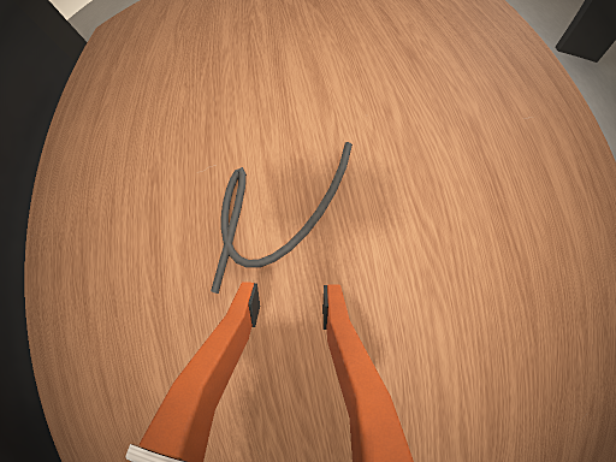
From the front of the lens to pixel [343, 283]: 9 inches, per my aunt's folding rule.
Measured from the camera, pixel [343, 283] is 9 inches away.
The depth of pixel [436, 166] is 10 inches.
